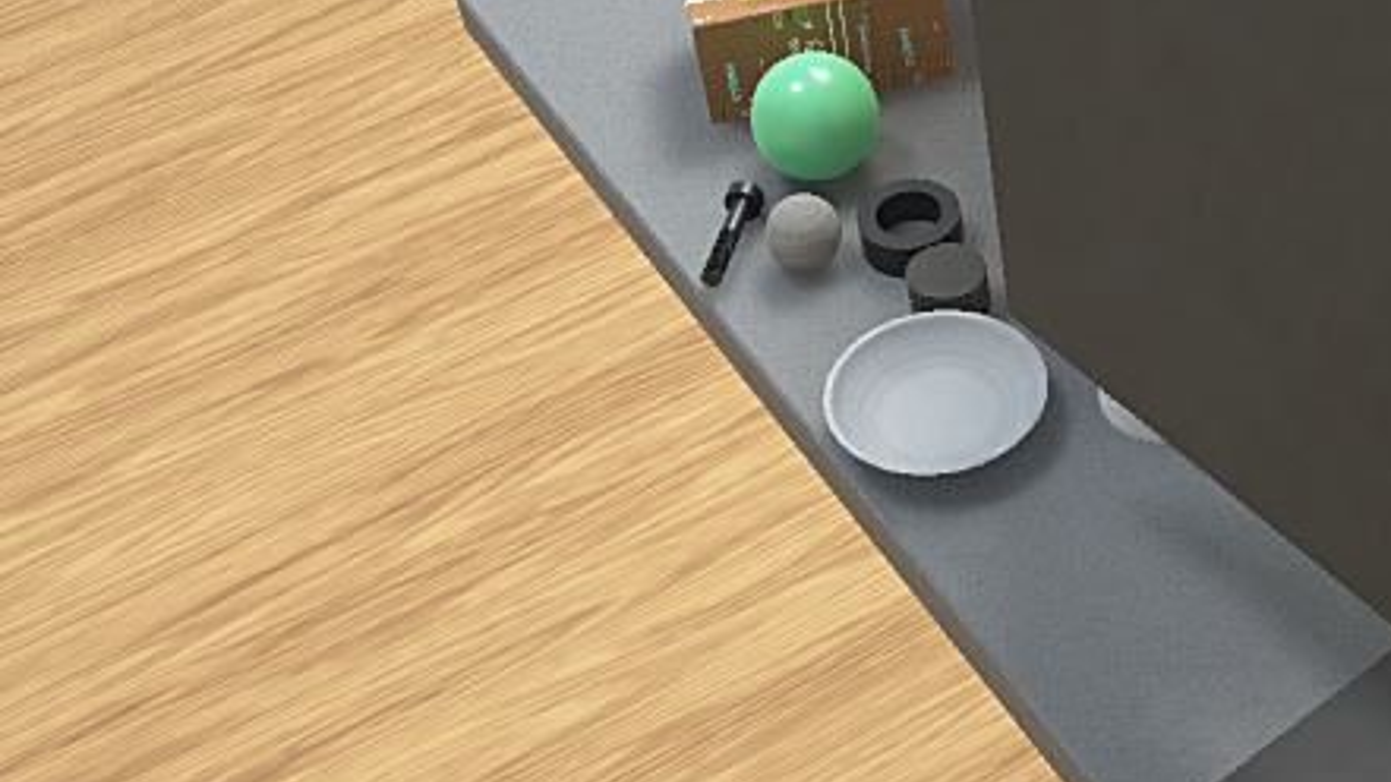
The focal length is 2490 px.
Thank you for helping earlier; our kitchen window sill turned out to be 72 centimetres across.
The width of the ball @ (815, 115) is 6.2 centimetres.
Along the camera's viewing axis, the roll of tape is 119.7 centimetres out.
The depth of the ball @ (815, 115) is 118.8 centimetres.
